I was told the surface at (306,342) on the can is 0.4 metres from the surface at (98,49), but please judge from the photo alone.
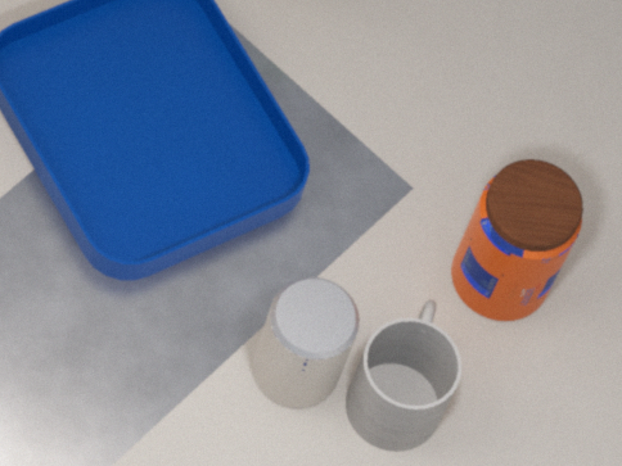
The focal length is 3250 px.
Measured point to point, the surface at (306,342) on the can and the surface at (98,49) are 0.38 metres apart.
